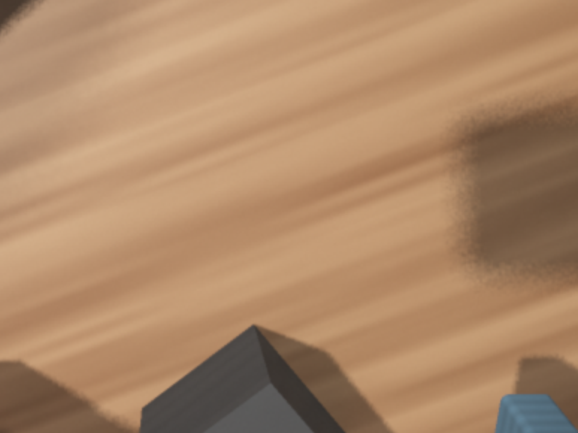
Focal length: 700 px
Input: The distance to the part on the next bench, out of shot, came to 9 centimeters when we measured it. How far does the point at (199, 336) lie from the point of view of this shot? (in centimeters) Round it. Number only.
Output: 13
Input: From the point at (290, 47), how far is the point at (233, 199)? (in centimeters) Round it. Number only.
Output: 3
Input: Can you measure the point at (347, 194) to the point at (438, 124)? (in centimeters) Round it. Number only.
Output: 2
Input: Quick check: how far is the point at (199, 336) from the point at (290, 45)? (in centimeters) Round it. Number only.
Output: 5
